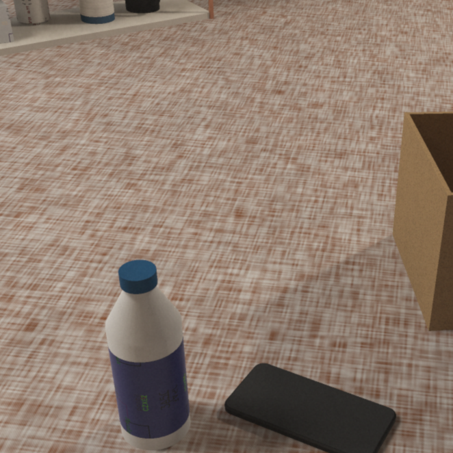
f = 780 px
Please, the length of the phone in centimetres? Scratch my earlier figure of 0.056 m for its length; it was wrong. 15.2 centimetres
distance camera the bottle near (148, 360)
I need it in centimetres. 63.9 centimetres
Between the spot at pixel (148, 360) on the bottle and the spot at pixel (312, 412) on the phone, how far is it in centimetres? 17.3 centimetres
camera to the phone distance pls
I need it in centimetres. 73.2 centimetres
